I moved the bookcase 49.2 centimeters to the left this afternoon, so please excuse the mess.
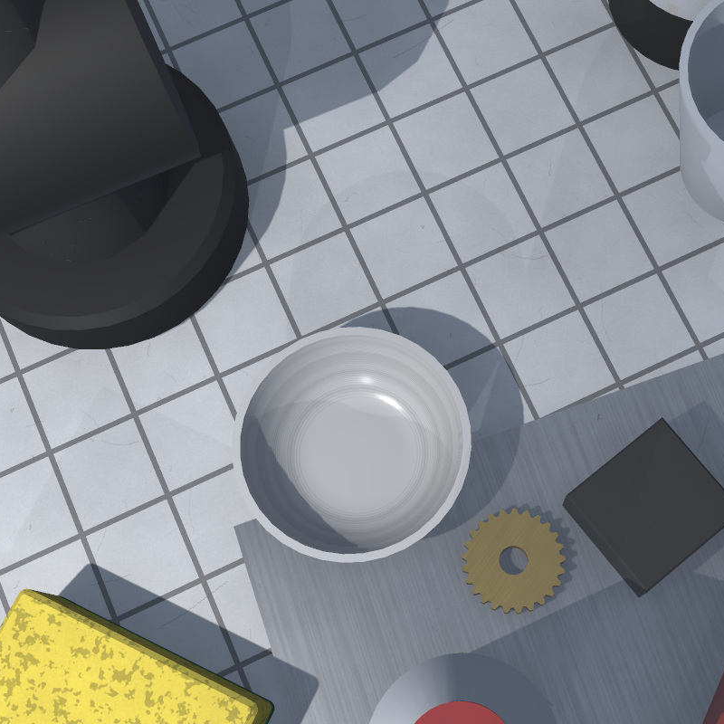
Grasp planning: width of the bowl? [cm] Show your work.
Distance from the camera ≈ 45.2 cm
Edge pixels: (232, 444), (471, 444)
Size in the image = 471 - 232 = 239 px
Focal length ≈ 1250 px
Physical size = distance from the camera × size in the image / focal length = 45.2 × 239 / 1250 = 8.6 cm
